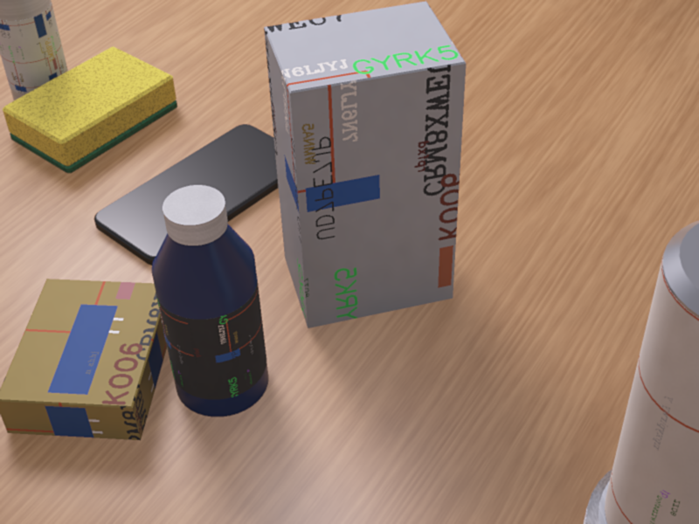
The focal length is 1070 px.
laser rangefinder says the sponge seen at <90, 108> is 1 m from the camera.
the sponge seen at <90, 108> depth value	1 m
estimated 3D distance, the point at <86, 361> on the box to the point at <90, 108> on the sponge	0.321 m
